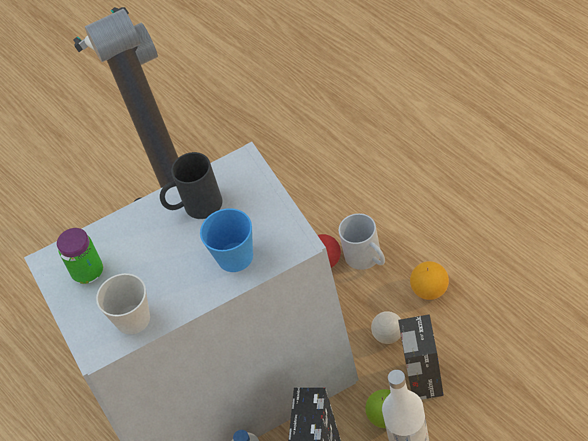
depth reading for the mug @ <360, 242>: 2.94 metres.
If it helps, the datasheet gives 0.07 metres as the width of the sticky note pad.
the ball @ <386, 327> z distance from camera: 2.73 metres.
